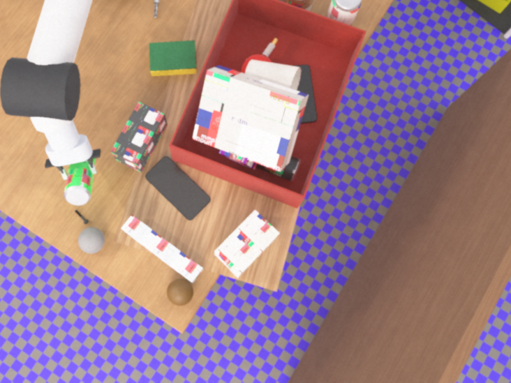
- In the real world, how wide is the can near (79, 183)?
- Approx. 0.05 metres
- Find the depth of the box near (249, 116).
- Approx. 1.23 metres
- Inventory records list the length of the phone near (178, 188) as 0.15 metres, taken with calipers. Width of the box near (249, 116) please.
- Approx. 0.21 metres
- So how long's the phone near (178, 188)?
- 0.15 metres
